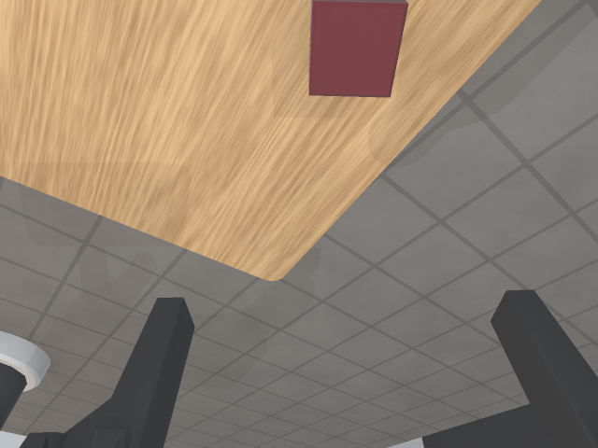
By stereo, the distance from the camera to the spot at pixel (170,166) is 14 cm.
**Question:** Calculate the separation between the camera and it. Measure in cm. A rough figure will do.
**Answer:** 14 cm.

